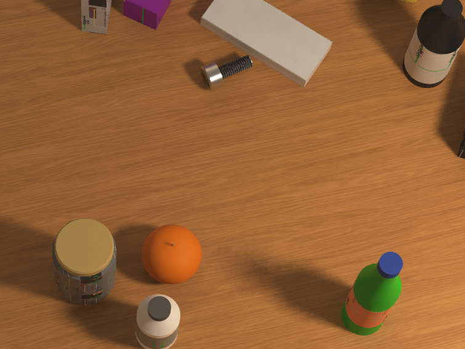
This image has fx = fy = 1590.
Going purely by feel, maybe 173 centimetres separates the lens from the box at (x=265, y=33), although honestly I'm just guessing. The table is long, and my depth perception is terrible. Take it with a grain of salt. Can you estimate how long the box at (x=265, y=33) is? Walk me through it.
Depth ≈ 229.8 cm
Opposite edges: (213, 1), (318, 65)
Apparent span = √((318 − 213)² + (65 − 1)²) = 123 px
Real span = depth × apparent span ÷ focal length = 229.8 × 123 ÷ 1590 = 17.8 cm
